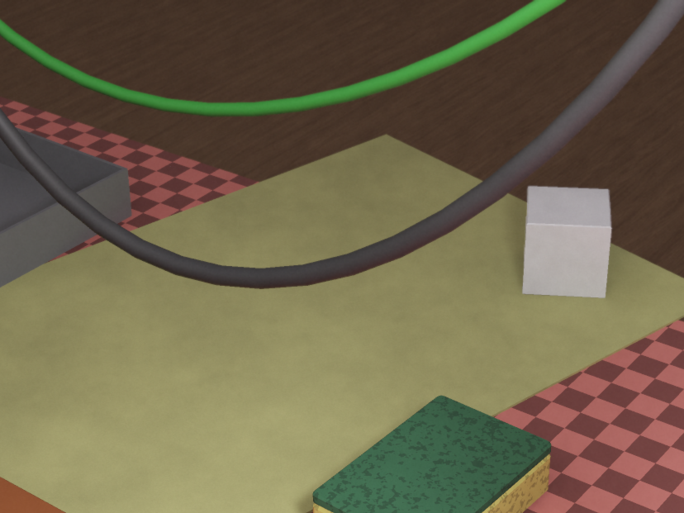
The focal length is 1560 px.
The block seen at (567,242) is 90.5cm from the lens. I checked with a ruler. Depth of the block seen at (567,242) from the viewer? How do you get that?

Distance from the camera = 90.5 cm (your figure)
Answer: 90.5 cm
